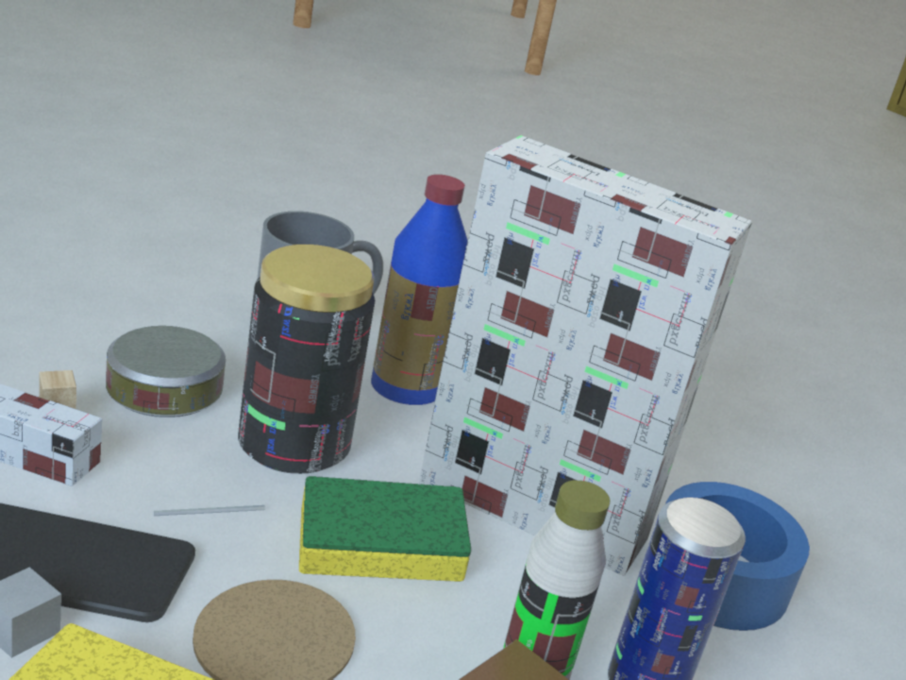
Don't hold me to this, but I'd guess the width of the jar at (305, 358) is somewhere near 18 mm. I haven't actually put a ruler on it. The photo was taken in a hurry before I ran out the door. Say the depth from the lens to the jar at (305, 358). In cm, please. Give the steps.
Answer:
Actual size ≈ 8.0 cm
Opposite edges: (247, 352), (364, 366)
Size in pixels = √((364 - 247)² + (366 - 352)²) = 118 px
Focal length ≈ 1130 px
Distance from the camera = focal length × actual size / size in pixels = 1130 × 8.0 / 118 = 76.6 cm
